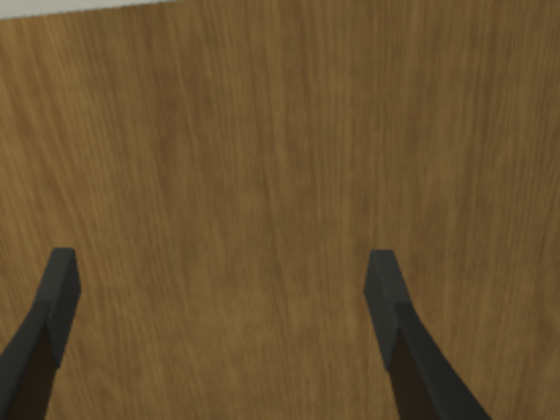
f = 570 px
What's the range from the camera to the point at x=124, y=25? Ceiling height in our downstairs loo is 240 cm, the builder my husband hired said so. That's 101.1 cm.
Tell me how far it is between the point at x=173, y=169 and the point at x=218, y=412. approx 81.6 cm
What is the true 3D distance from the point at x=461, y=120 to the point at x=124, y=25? ~70.8 cm
